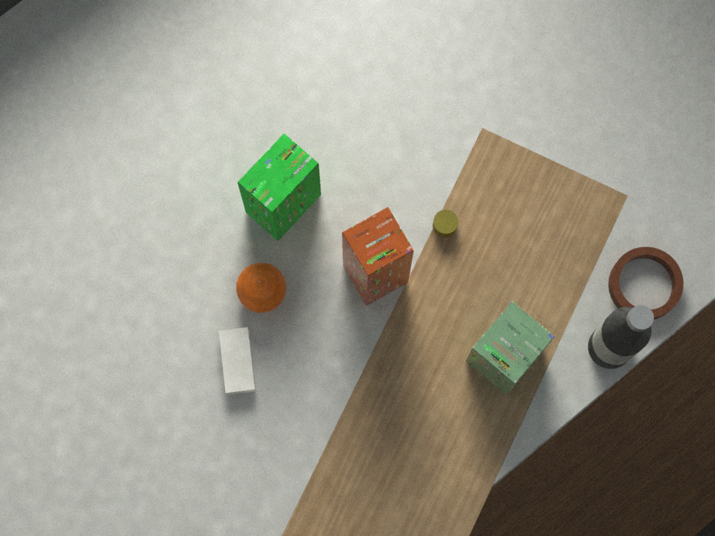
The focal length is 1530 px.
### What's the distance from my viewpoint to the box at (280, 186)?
Approximately 1.96 meters

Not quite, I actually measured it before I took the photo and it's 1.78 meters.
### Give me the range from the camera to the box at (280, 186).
1.78 meters

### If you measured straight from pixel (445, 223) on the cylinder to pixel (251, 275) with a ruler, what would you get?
Approximately 0.25 meters

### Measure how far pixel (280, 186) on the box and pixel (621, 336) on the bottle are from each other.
Approximately 0.43 meters

